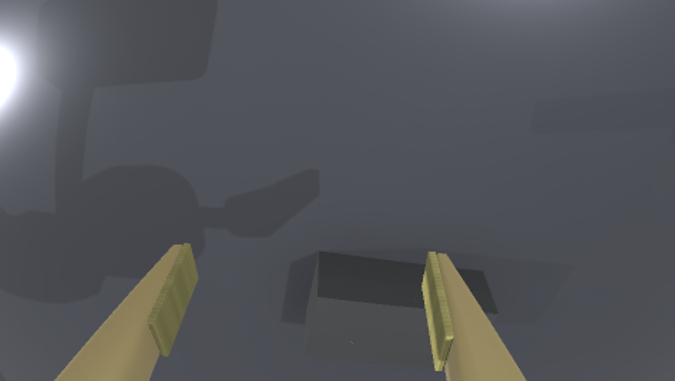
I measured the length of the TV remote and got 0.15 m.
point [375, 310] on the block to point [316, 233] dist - 0.046 m
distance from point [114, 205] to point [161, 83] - 0.073 m
